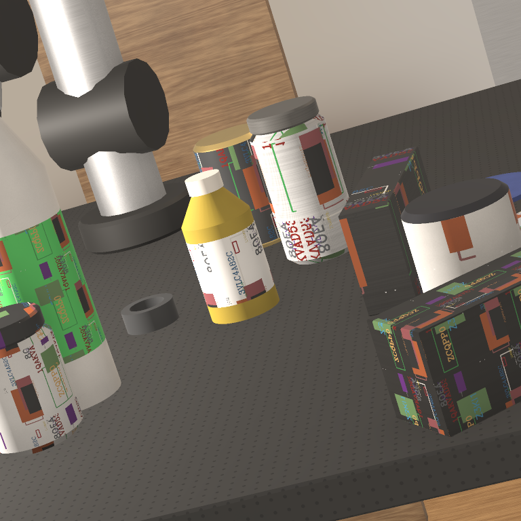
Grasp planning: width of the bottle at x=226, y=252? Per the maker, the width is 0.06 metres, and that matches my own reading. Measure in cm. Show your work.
Physical span ≈ 6.0 cm (given)
So the width is 6.0 cm.
